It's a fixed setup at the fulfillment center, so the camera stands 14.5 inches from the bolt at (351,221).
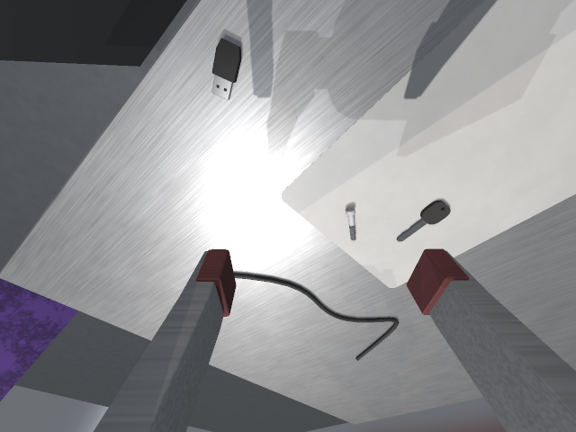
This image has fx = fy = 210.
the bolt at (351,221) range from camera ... 14.5 inches
